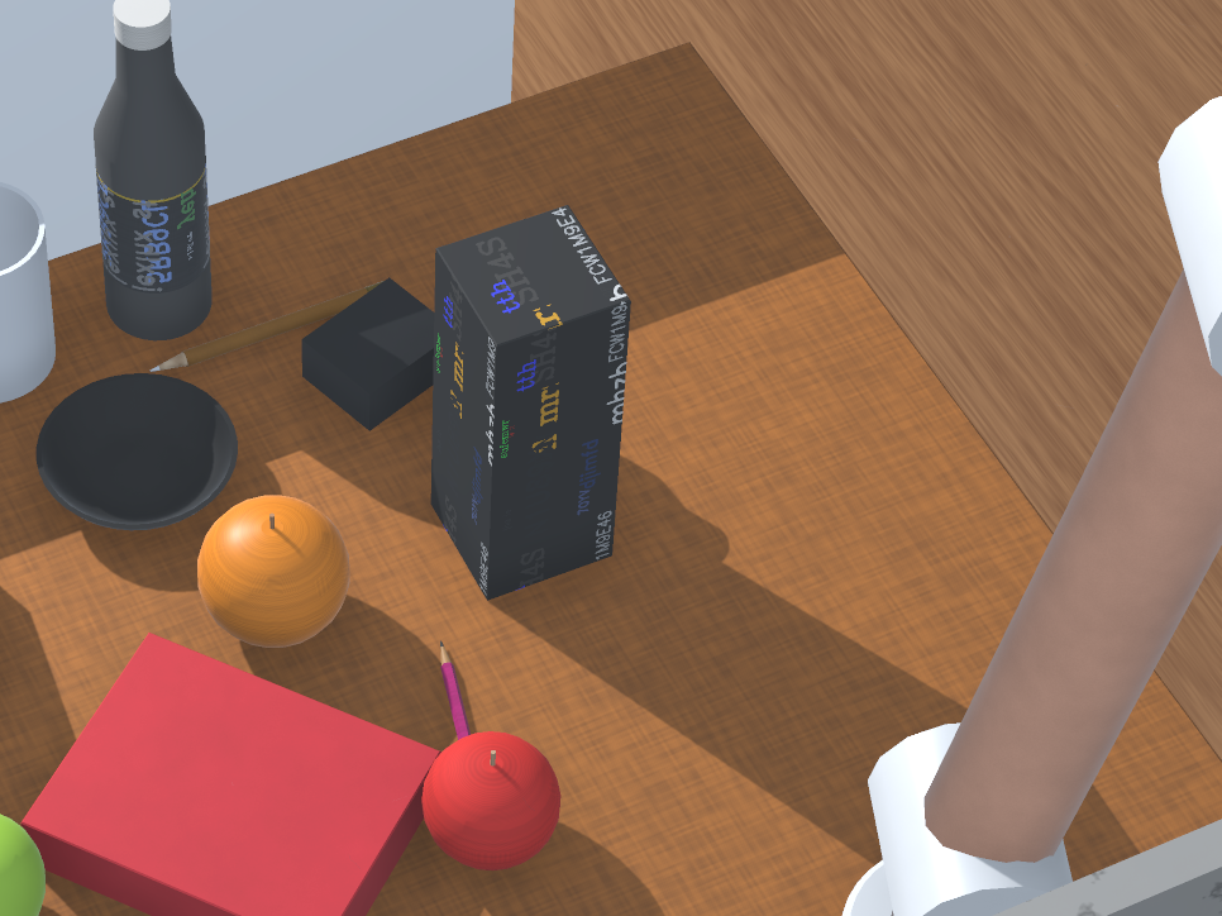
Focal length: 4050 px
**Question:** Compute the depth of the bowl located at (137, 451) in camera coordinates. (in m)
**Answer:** 2.21 m.

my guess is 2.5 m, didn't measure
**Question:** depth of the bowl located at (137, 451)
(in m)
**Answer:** 2.21 m.

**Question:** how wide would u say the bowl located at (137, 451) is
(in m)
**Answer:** 0.11 m.

